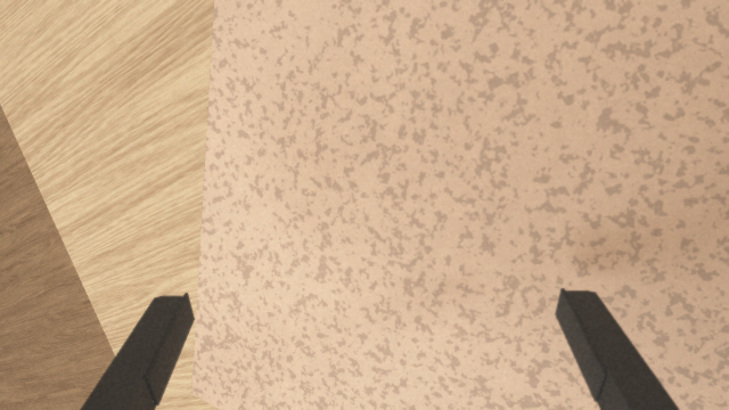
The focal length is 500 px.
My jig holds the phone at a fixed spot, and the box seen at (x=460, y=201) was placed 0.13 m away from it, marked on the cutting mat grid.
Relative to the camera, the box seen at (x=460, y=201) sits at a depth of 0.13 m.
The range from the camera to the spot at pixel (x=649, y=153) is 0.109 m.
